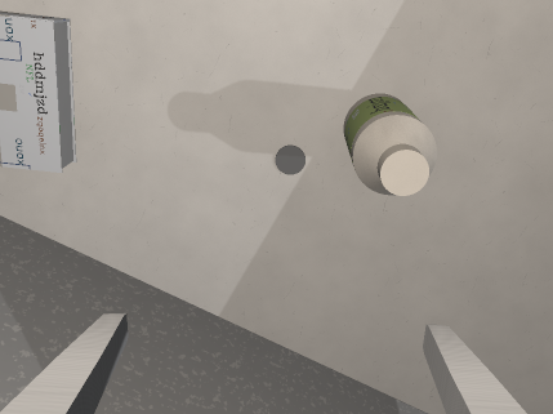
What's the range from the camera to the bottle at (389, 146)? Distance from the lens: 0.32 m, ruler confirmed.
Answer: 0.32 m, going by the figure you gave.
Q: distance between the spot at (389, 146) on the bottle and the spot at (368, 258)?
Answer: 0.17 m
